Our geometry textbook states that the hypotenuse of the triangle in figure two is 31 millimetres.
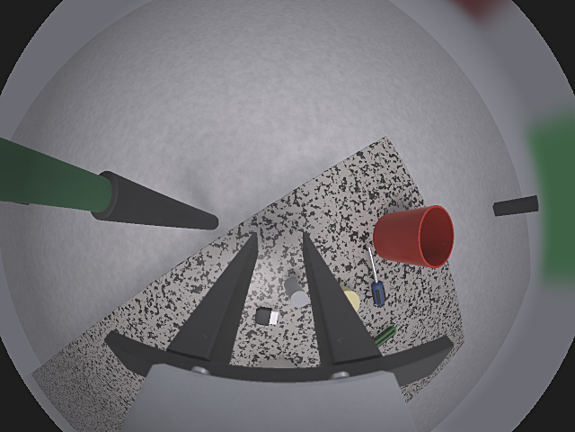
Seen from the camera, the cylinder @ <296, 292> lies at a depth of 213 millimetres.
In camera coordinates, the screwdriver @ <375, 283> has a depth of 282 millimetres.
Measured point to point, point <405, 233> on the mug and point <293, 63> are 1639 millimetres apart.
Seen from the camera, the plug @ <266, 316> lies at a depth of 261 millimetres.
